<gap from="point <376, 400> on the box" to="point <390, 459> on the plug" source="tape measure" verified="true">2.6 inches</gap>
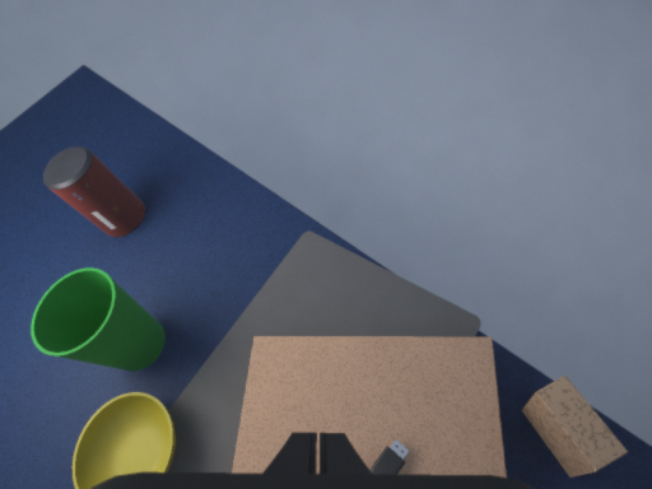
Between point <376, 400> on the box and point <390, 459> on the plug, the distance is 2.6 inches.
